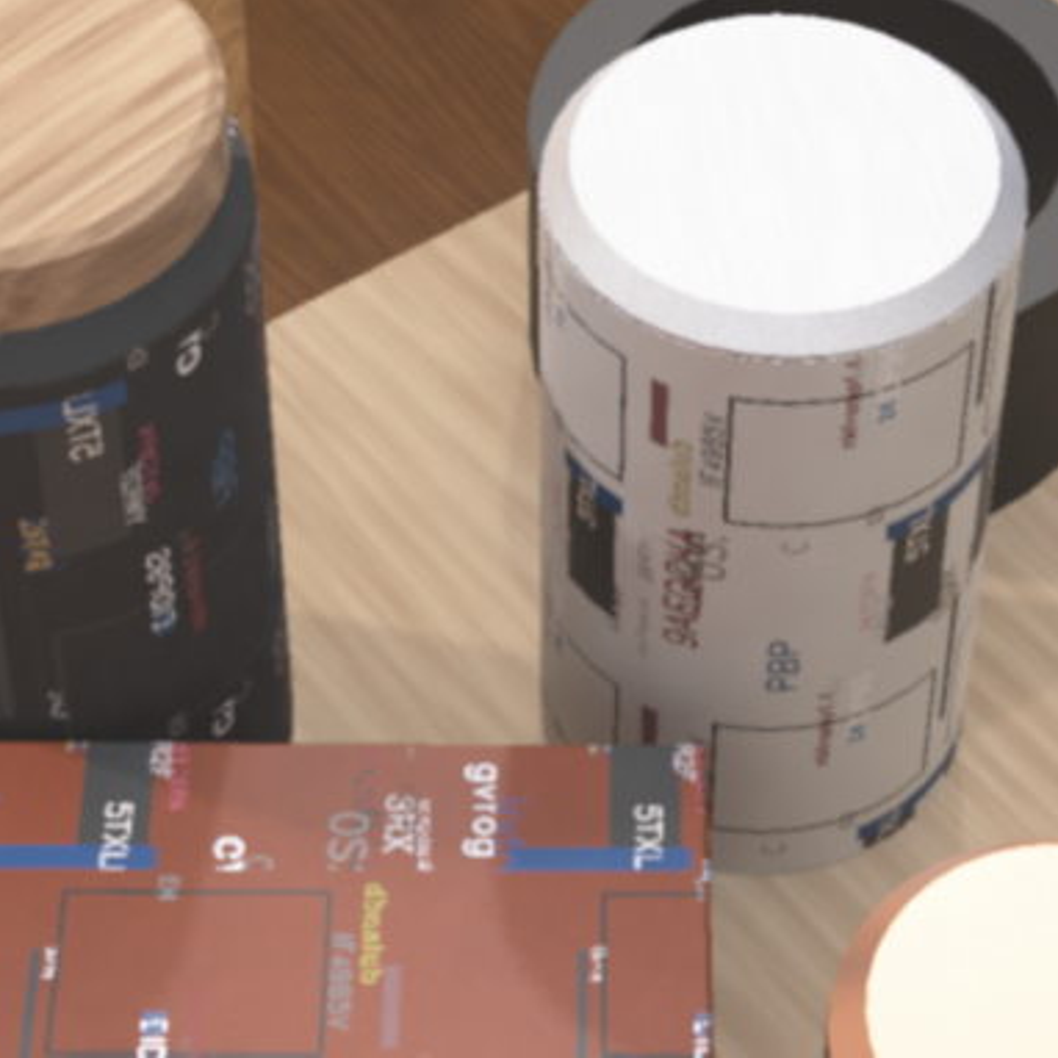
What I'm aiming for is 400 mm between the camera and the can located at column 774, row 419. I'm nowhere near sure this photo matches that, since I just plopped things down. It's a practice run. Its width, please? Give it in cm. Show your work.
Distance from the camera ≈ 55.1 cm
Opposite edges: (541, 447), (995, 447)
Span in the image = 995 - 541 = 454 px
Focal length ≈ 3920 px
Physical span = distance from the camera * span in the image / focal length = 55.1 * 454 / 3920 = 6.4 cm
